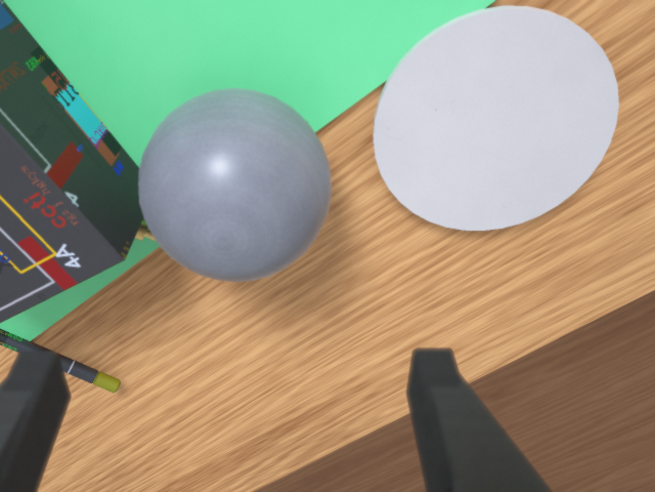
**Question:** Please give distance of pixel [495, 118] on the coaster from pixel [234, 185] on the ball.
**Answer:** Approx. 11 centimetres.

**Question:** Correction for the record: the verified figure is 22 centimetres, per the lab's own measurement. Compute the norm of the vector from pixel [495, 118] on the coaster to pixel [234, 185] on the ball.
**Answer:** 22 centimetres.

